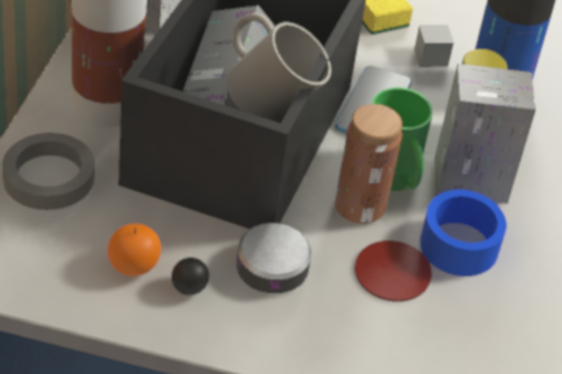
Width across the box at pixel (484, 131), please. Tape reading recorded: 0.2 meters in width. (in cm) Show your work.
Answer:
Actual span ≈ 20.0 cm, as given
Answer: 20.0 cm
